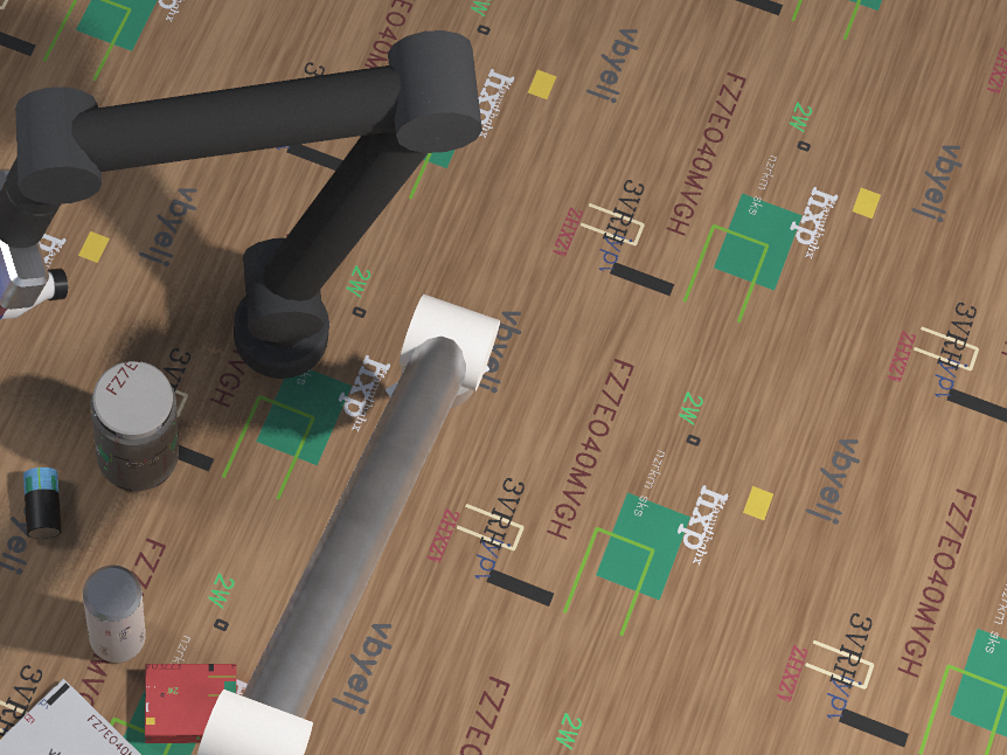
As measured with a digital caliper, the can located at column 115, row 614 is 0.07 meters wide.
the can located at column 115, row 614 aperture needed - 0.07 meters
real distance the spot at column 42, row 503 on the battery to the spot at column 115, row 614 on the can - 0.26 meters
